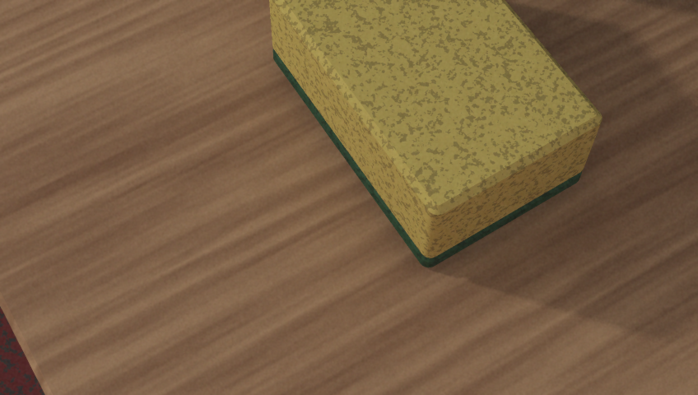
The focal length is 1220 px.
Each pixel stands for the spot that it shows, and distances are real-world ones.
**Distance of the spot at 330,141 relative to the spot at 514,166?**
My estimate is 7 cm.

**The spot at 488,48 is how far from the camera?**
The camera is 35.8 cm from the spot at 488,48.

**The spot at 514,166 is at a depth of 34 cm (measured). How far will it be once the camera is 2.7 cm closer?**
It works out to 31.3 cm.

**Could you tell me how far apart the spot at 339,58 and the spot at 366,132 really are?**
Straight line: 2.4 cm.

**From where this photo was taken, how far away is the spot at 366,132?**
The camera is 34.9 cm from the spot at 366,132.

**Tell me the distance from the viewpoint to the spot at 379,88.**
That's 35 cm.

